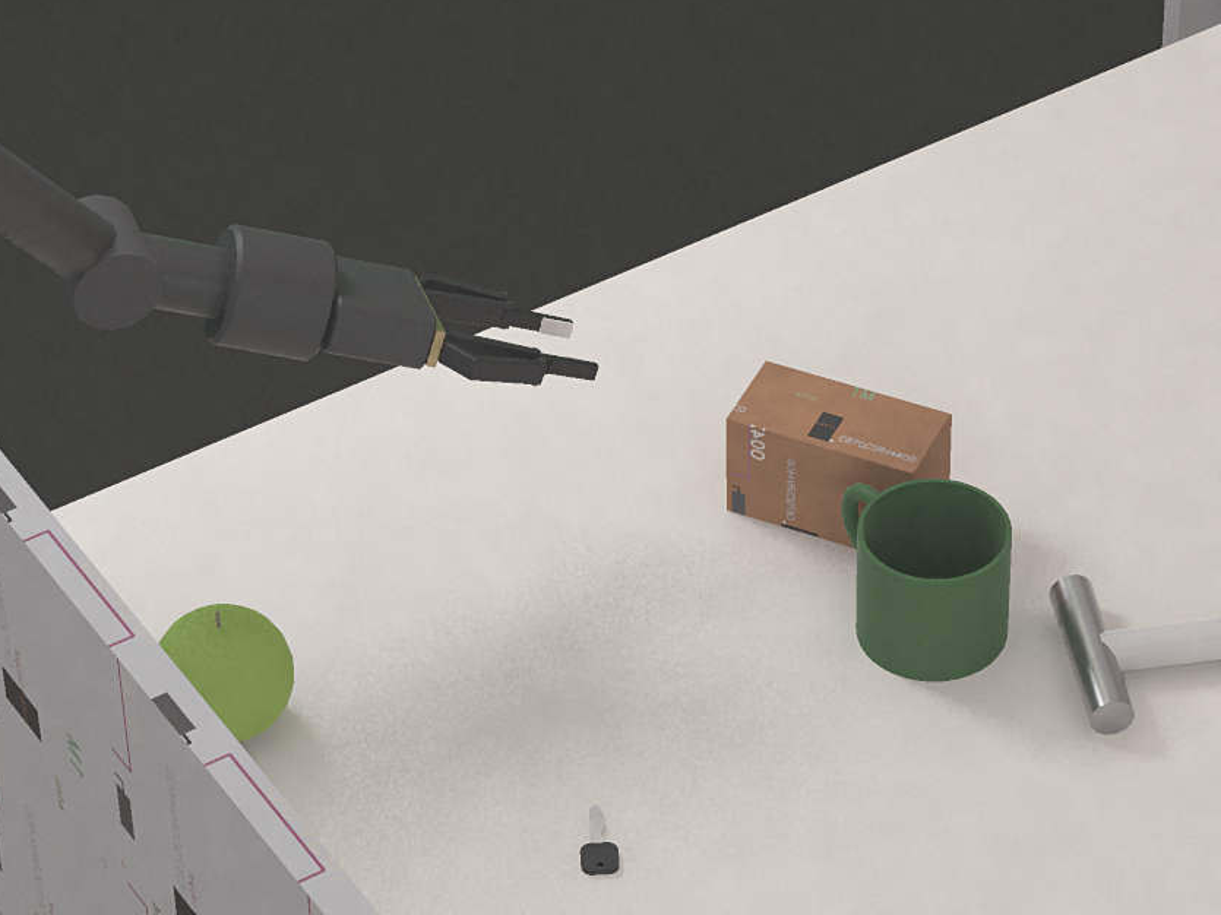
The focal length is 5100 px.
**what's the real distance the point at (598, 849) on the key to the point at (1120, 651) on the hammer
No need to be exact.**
That's roughly 0.3 metres.

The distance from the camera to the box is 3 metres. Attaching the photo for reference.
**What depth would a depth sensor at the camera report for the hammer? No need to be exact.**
The depth is 2.9 metres.

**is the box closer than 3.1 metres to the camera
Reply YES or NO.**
YES.

